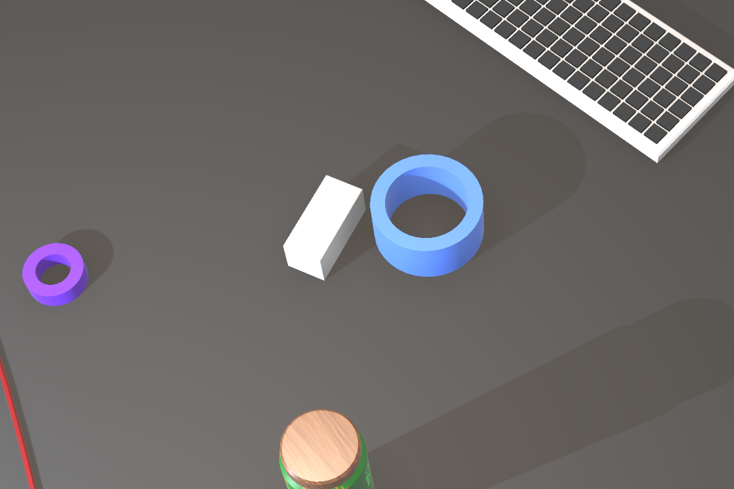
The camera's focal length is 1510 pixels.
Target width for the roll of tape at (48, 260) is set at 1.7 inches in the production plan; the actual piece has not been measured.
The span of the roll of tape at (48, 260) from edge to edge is 2.1 inches.
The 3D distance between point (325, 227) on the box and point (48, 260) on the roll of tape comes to 10.1 inches.
